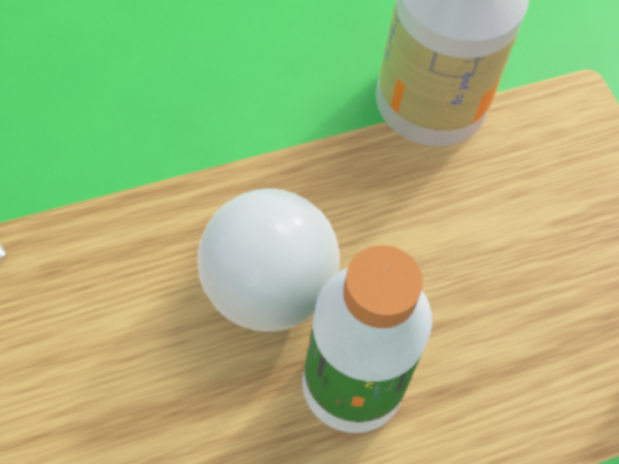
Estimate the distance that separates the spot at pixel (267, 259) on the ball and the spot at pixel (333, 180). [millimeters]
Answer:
Around 109 mm
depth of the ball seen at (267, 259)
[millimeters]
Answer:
Around 467 mm
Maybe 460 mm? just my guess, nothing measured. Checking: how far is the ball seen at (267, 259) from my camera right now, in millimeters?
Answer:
Around 467 mm
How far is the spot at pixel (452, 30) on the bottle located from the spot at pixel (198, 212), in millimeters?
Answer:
Around 159 mm
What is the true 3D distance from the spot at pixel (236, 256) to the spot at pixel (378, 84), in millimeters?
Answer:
Around 161 mm
